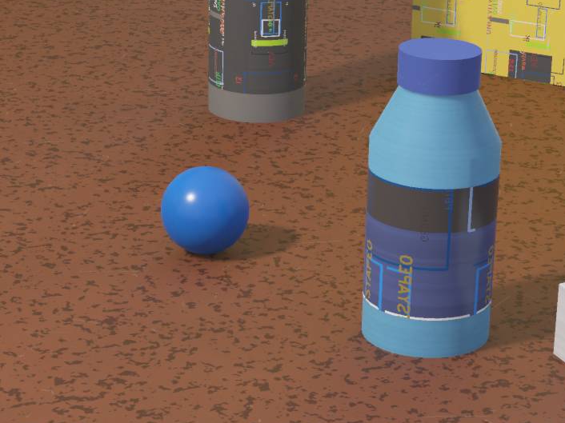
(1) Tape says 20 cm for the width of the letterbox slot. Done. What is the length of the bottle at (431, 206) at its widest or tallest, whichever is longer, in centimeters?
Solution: About 11.6 cm, I think.
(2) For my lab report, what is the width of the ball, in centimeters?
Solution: Probably around 3.6 cm.
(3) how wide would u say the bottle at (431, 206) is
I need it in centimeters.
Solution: Looks like 4.7 cm.
